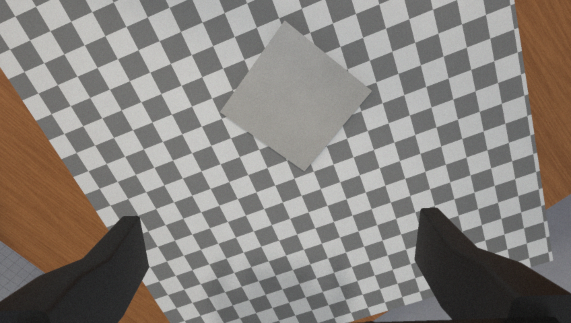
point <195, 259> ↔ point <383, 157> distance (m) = 0.21
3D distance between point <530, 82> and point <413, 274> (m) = 0.21
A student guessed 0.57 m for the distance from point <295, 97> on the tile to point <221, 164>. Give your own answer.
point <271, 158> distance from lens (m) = 0.33
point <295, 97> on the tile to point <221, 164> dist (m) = 0.09
